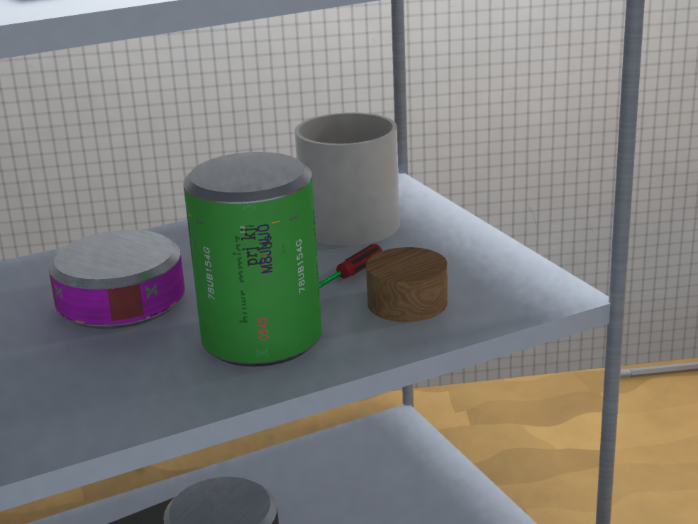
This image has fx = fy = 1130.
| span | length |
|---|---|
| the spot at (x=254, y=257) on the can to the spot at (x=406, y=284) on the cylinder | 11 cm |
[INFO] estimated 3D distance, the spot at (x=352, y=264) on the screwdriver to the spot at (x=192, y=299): 10.9 cm
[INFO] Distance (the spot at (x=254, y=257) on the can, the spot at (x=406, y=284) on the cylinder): 11 cm
